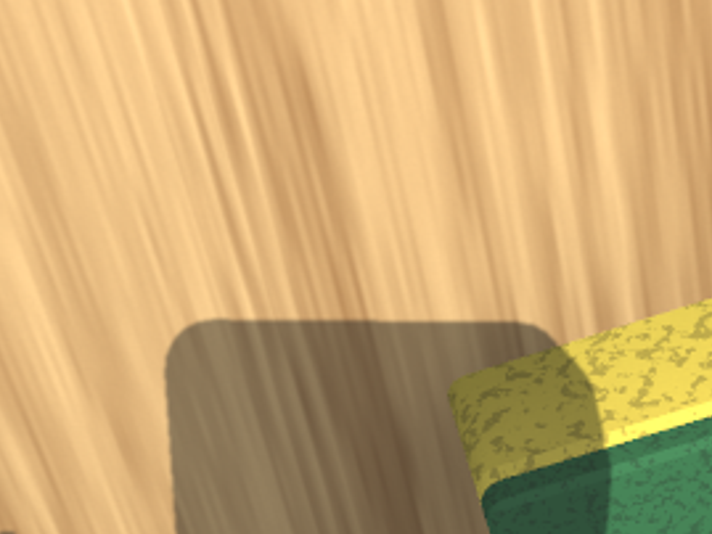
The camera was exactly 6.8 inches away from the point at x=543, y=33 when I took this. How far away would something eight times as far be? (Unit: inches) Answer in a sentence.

It works out to 54.4 inches.

